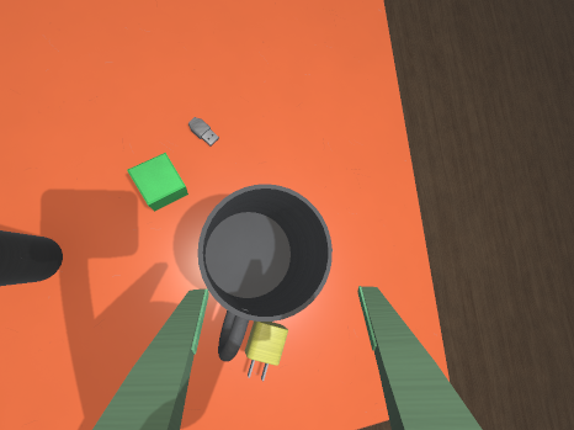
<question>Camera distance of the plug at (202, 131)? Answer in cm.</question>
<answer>approximately 27.4 centimeters</answer>
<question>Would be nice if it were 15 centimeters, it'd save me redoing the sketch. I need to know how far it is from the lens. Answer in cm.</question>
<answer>approximately 27.4 centimeters</answer>
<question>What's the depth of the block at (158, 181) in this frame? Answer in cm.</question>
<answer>approximately 23.2 centimeters</answer>
